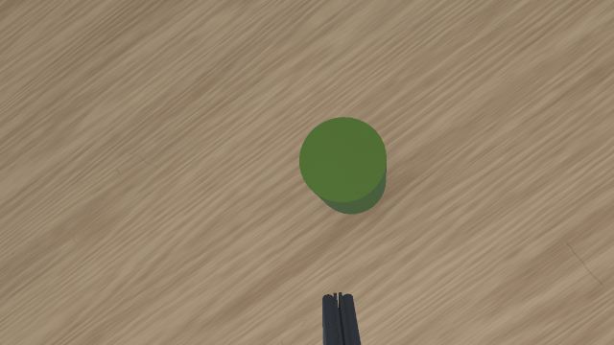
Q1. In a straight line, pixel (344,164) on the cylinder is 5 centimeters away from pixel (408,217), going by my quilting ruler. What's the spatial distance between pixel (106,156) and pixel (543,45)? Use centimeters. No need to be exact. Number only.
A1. 22

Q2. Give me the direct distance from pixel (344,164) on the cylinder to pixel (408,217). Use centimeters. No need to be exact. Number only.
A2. 5

